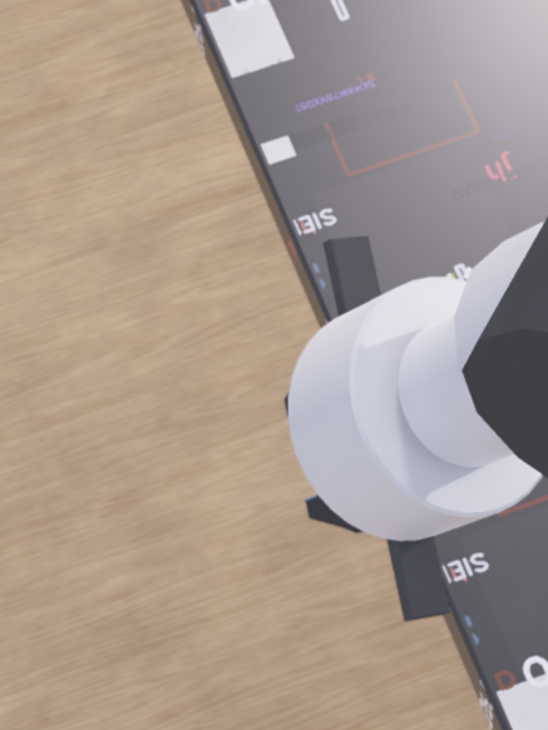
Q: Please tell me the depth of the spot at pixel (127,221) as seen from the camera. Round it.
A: It's about 215cm away.
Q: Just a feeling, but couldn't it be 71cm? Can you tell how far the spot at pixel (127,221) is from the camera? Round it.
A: Roughly 215cm from the viewpoint.
